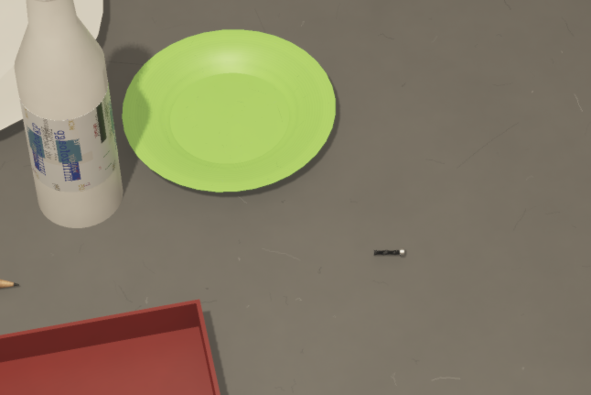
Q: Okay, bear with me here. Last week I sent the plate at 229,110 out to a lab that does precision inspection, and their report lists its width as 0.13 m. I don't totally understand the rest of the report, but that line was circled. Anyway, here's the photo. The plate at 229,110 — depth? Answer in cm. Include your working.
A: Actual size ≈ 13.0 cm (from the question)
Endpoints: (123, 110), (335, 110)
Apparent size = 335 - 123 = 212 px
Focal length ≈ 2480 px
Distance from the camera = focal length · actual size / apparent size = 2480 · 13.0 / 212 = 152.1 cm
